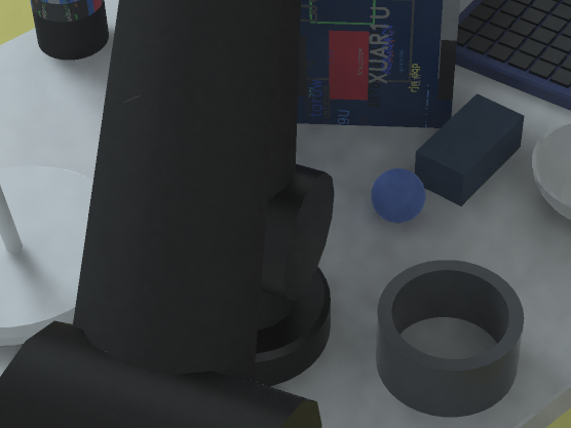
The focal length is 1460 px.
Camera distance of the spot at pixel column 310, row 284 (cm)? Roughly 98.3 cm.
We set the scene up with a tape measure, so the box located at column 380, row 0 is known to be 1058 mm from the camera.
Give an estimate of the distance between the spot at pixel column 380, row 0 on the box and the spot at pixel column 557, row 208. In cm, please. Roughly 19.7 cm.
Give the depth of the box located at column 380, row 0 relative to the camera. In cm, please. 105.8 cm.
